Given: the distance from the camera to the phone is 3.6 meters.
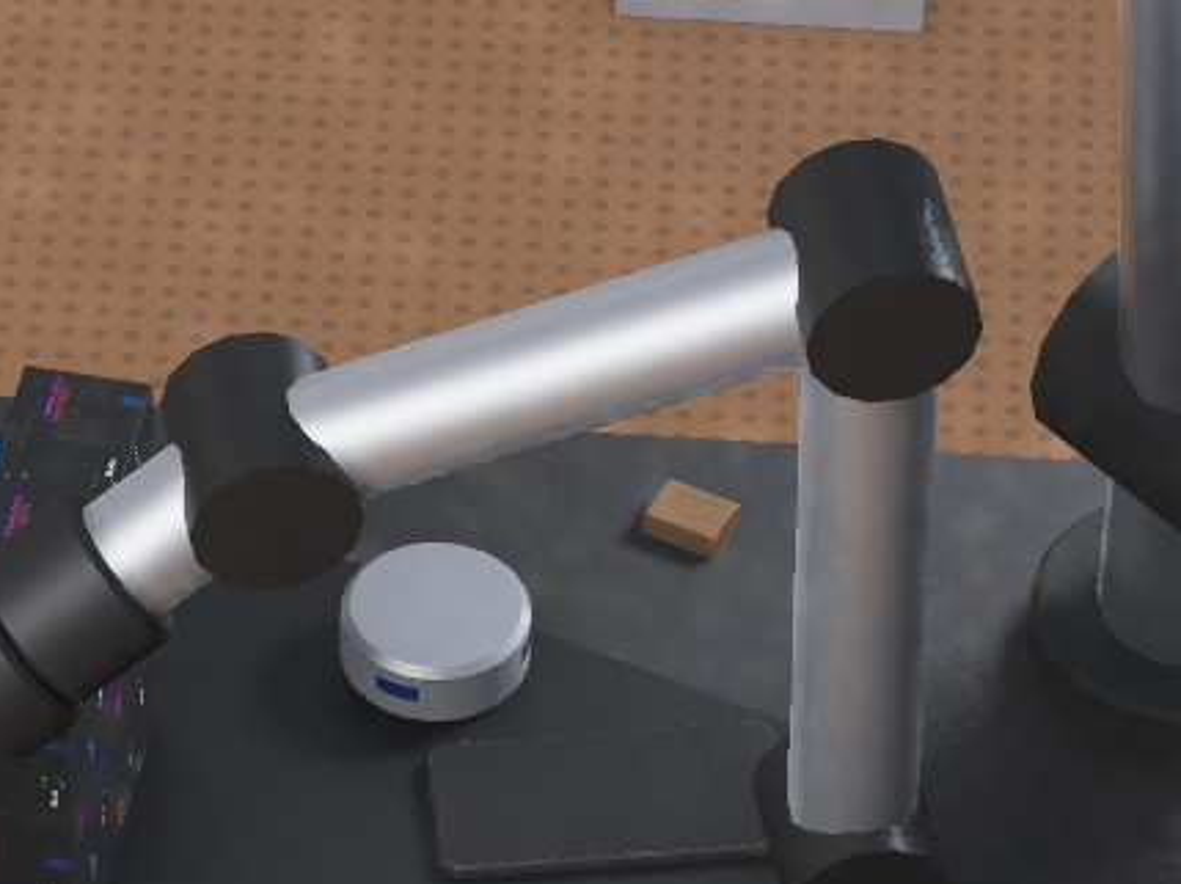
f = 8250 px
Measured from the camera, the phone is 3.6 meters away.
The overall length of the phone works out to 0.14 meters.
